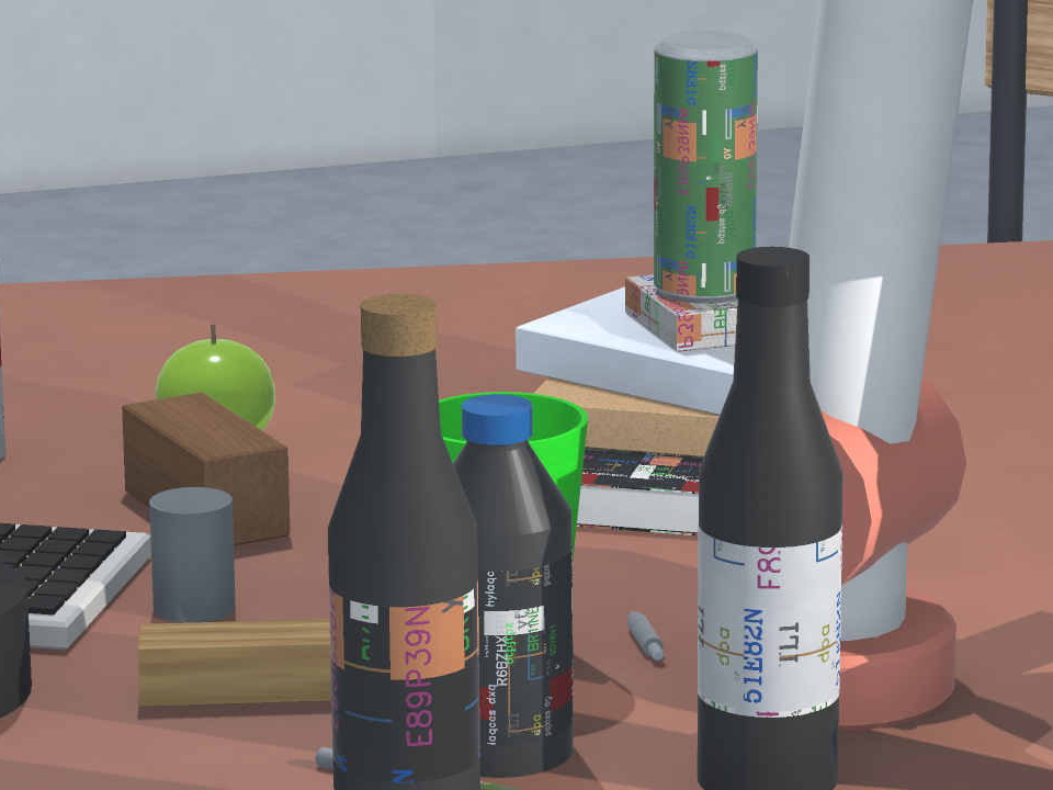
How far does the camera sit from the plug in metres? About 1.89 m.
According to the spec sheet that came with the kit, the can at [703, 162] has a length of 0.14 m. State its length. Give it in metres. From what you told me, 0.14 m.
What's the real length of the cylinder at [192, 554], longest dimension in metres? 0.06 m.
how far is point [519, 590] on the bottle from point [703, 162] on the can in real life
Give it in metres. I get 0.43 m.
